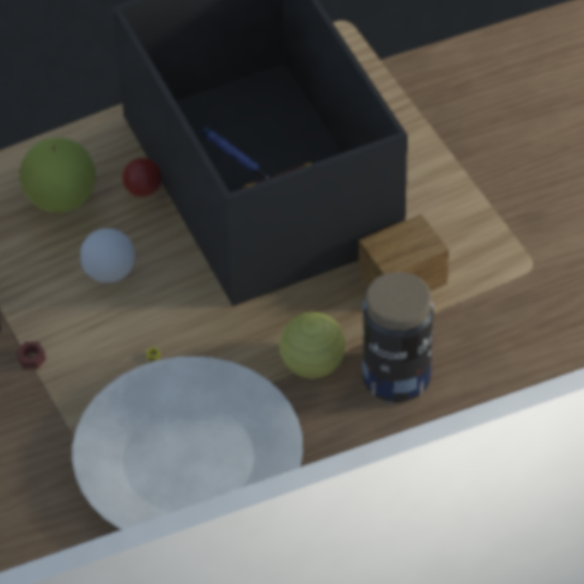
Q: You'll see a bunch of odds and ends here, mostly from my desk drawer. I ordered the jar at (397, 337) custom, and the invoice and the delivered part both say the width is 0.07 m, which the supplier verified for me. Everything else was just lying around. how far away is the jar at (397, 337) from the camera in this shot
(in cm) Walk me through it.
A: Physical size = 7.0 cm, as given
Opposite edges: (362, 337), (431, 337)
Apparent size = 431 - 362 = 69 px
Focal length ≈ 2550 px
Distance = focal length · physical size / apparent size = 2550 · 7.0 / 69 = 258.7 cm
